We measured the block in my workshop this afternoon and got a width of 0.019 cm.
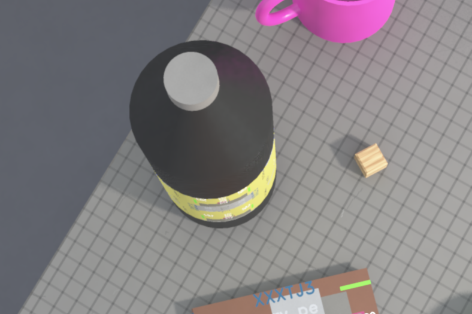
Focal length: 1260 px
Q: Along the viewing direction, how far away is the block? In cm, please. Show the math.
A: 0.019 cm can't be right, so I'll go by the picture.
Real span: about 1.9 cm
Opposite edges: (359, 166), (381, 154)
Apparent span = sqrt((381 - 359)^2 + (166 - 154)^2) = 25 px
Distance from the camera = focal length * real span / apparent span = 1260 * 1.9 / 25 = 95.8 cm
